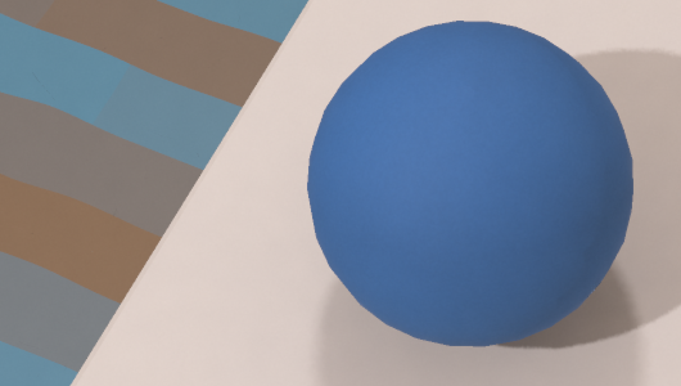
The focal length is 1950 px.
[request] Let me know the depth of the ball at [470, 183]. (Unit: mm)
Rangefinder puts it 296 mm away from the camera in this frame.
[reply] 296 mm
